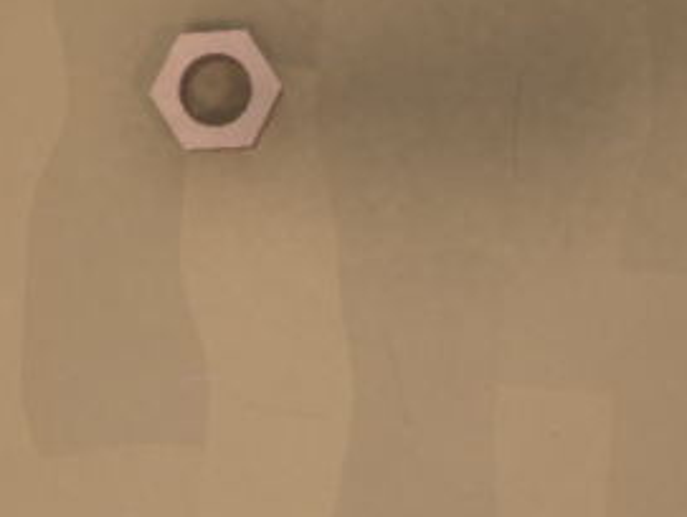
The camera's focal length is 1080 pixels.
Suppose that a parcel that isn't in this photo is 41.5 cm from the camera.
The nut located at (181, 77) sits 35.8 cm from the camera.
